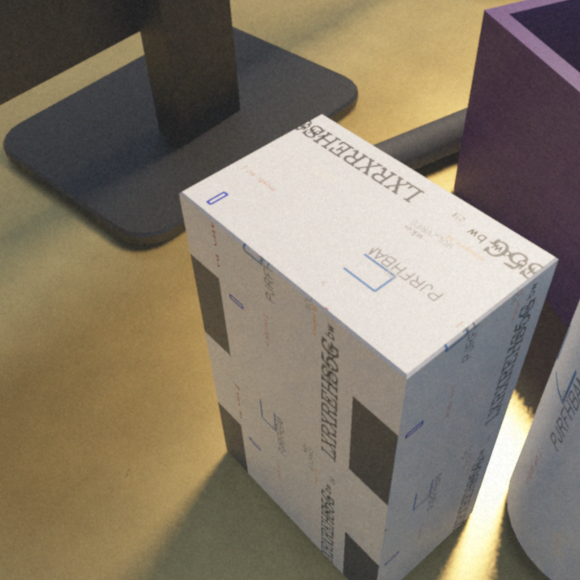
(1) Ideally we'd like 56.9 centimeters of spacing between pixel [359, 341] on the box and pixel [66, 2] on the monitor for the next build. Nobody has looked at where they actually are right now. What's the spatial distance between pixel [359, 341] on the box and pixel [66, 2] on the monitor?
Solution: Approximately 31.7 centimeters.
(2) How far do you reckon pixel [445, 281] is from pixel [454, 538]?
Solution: Approximately 16.4 centimeters.
